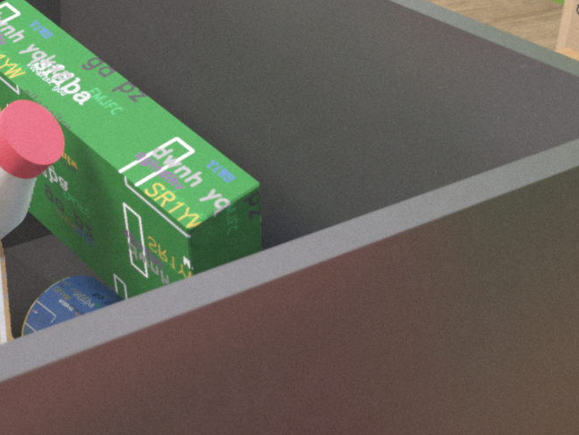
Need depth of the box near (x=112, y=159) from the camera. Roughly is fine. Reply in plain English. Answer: About 58 cm.
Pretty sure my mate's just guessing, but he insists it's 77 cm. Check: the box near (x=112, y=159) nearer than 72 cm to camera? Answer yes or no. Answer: yes
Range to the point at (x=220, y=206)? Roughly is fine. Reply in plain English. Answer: Depth: 56 cm.
